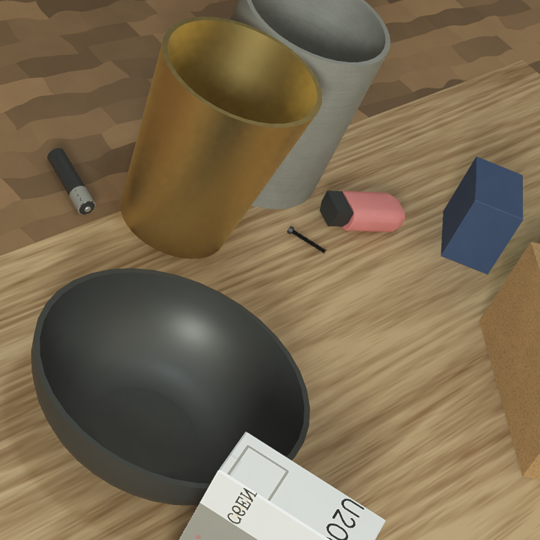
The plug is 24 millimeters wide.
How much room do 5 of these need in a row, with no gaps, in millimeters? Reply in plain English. Going by the figure you gave, it's 120 millimetres.
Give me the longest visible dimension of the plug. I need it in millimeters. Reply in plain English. The span of the plug along its longest direction is 52 millimetres.
